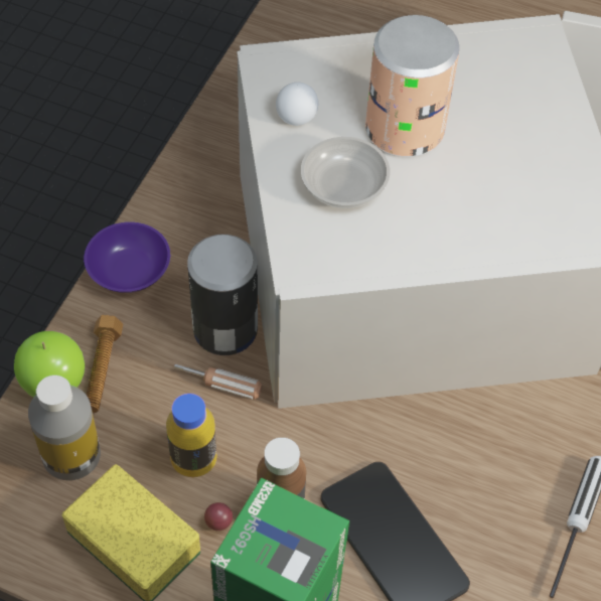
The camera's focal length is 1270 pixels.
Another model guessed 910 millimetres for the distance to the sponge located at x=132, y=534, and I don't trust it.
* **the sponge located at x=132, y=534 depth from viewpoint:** 1124 millimetres
